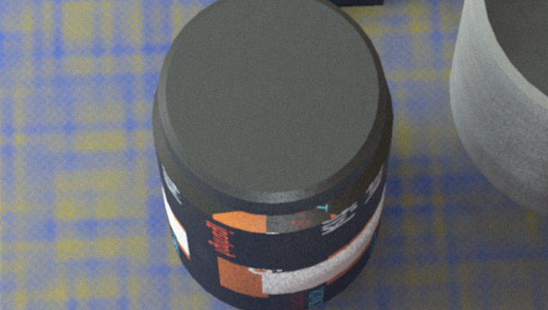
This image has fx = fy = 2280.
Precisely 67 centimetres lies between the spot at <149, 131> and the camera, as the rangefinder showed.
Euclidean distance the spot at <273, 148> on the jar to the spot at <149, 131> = 12.5 centimetres
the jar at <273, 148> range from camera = 55.1 centimetres
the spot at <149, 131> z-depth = 67 centimetres
